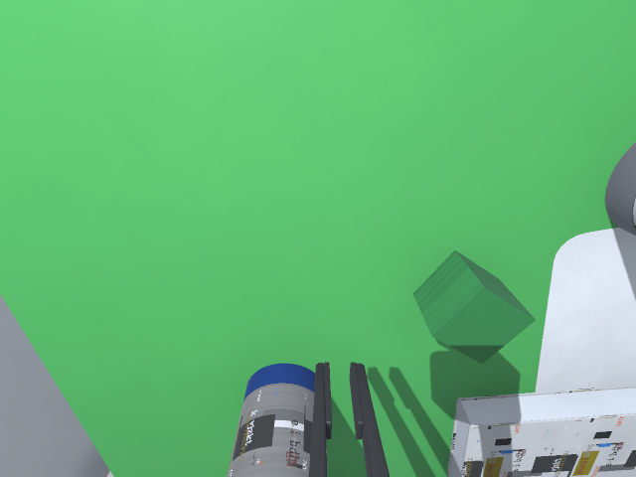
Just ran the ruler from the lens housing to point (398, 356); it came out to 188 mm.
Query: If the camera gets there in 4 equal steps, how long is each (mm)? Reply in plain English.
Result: That comes to 47 mm.
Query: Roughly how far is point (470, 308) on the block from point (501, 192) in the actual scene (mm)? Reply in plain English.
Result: Straight line: 53 mm.
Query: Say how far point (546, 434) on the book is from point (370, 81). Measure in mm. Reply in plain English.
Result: I get 218 mm.
